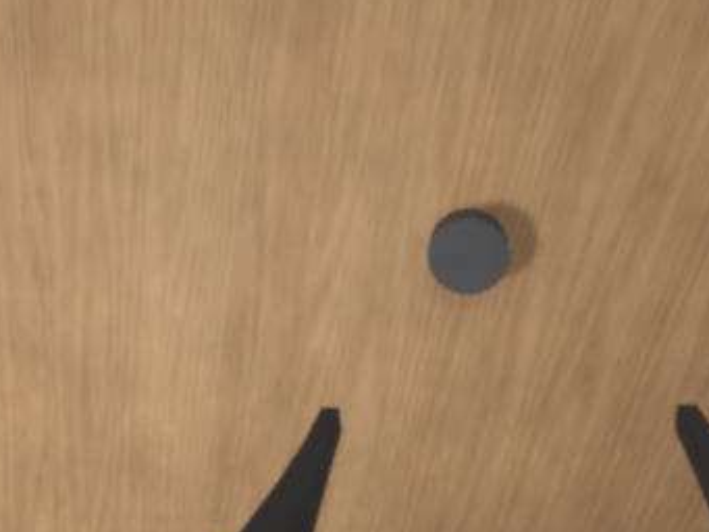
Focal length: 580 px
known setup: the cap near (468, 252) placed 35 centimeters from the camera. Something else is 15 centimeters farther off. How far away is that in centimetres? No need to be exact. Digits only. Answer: 50
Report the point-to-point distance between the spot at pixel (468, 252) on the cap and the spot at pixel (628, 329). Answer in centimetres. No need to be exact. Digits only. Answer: 13
